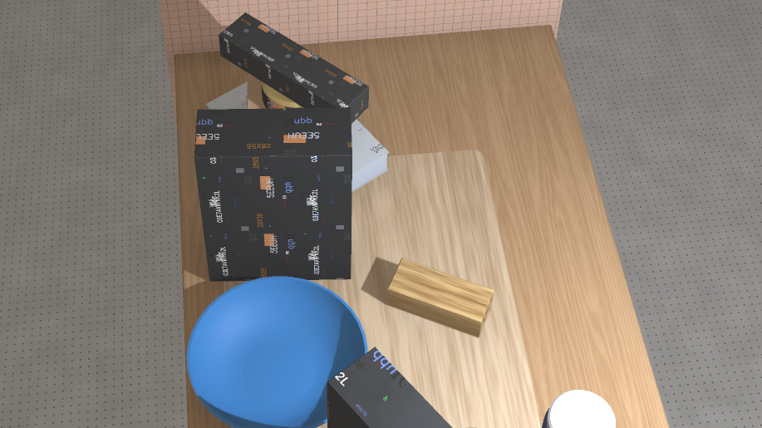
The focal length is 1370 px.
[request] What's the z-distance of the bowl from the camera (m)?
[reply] ~1.5 m.
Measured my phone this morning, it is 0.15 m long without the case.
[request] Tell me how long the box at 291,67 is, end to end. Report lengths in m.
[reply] ~0.19 m.
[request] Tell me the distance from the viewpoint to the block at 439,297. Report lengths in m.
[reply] ~1.51 m.
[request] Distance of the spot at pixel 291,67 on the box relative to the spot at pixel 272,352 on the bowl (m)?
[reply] ~0.32 m.
